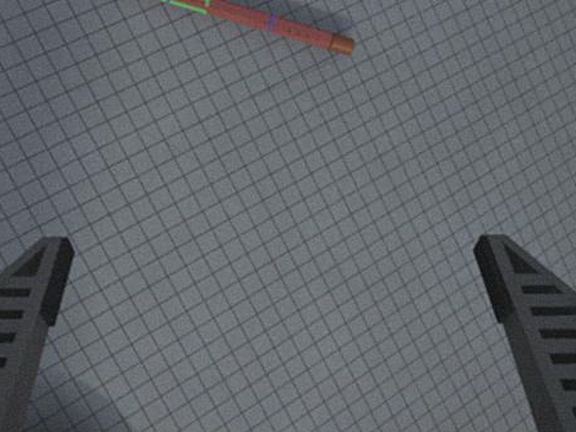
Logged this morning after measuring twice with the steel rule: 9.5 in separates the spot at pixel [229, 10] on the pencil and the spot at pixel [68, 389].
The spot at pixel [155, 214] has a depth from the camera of 12 in.
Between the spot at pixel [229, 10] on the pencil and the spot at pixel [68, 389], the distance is 9.5 in.
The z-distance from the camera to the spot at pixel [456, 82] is 14.3 in.
